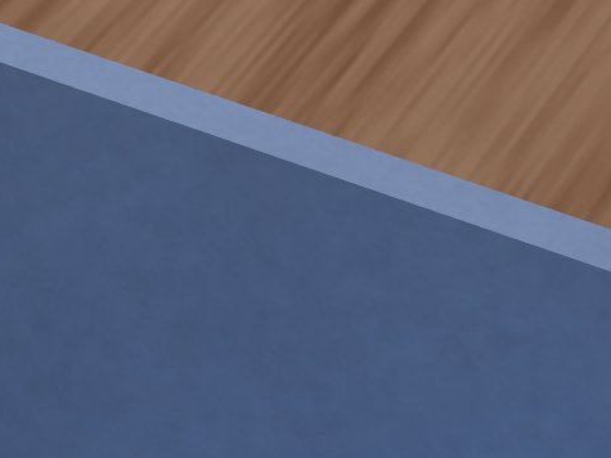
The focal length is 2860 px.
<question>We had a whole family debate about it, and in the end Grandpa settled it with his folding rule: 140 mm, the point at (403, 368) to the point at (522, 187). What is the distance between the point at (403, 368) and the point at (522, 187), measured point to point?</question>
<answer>140 mm</answer>
